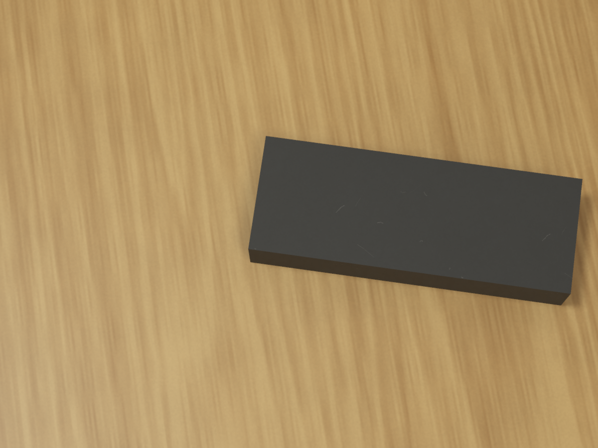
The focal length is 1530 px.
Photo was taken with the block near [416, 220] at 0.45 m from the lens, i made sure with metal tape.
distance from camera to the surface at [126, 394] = 0.456 m
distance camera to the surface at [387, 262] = 0.447 m
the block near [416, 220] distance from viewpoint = 0.45 m
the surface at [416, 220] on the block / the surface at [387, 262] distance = 0.015 m
